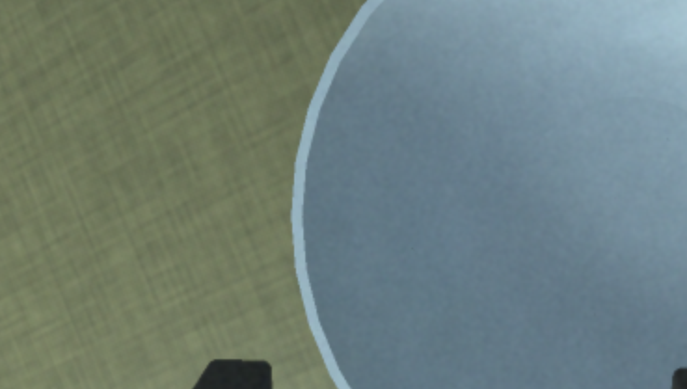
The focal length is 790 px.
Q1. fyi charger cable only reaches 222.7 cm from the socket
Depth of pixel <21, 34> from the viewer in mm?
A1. About 302 millimetres from the camera.

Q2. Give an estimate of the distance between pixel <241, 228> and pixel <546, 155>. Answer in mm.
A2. Roughly 106 millimetres in a straight line.

